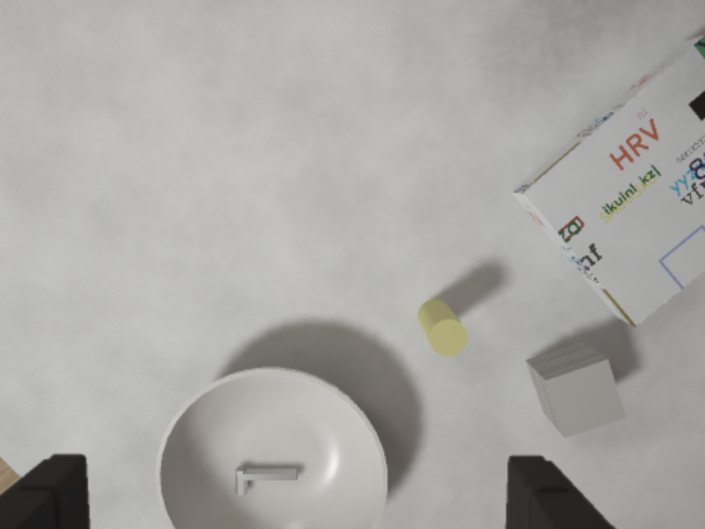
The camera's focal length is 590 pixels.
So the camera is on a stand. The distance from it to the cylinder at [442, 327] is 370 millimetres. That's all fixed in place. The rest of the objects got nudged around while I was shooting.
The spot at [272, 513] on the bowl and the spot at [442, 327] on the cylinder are 202 millimetres apart.
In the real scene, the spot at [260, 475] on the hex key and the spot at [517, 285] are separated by 233 millimetres, point to point.
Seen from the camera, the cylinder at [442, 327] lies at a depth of 370 millimetres.
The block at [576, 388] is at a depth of 394 millimetres.
